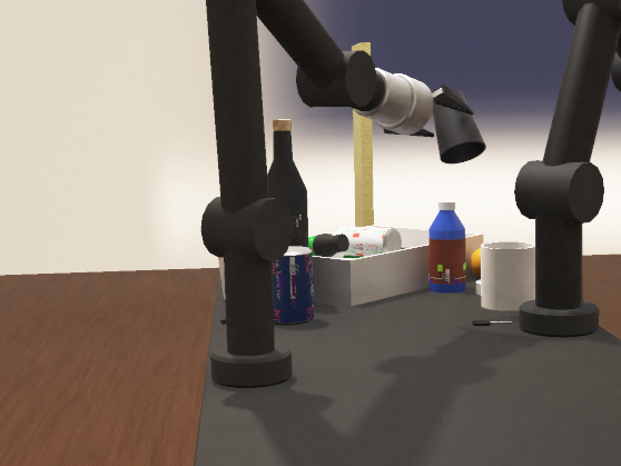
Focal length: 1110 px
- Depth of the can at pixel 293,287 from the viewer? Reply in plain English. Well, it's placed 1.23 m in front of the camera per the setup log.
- The camera is separated from the can at pixel 293,287 by 1.23 m.
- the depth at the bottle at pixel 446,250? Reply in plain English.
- The depth of the bottle at pixel 446,250 is 1.4 m.
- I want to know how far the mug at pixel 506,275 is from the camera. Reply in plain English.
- Seen from the camera, the mug at pixel 506,275 lies at a depth of 1.28 m.
